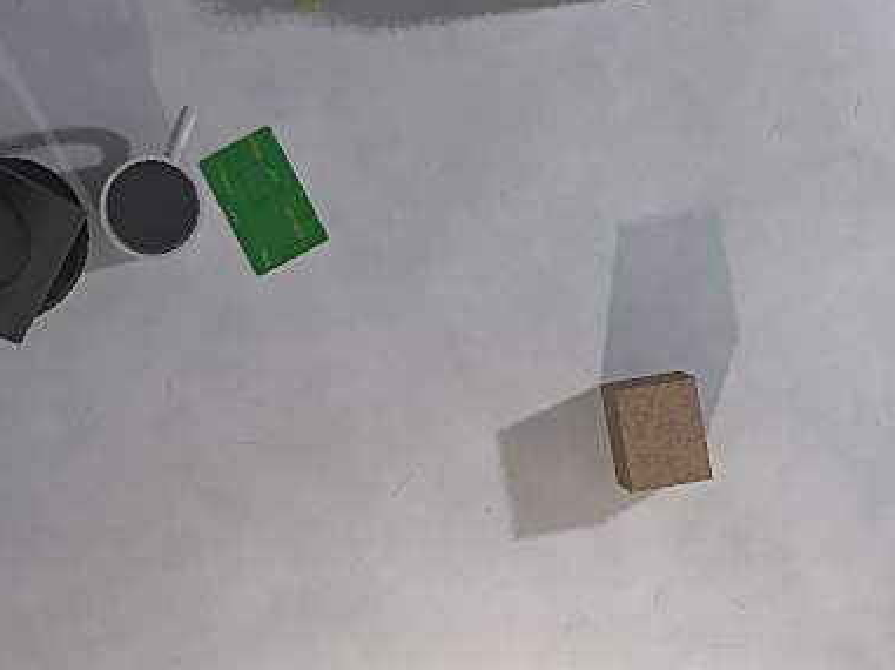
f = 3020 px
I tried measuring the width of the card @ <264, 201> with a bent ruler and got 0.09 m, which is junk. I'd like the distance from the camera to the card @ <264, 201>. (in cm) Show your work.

True span ≈ 5.3 cm
Opposite edges: (229, 218), (300, 181)
Apparent span = √((300 - 229)² + (218 - 181)²) = 80 px
Depth = focal length · true span / apparent span = 3020 · 5.3 / 80 = 200.1 cm
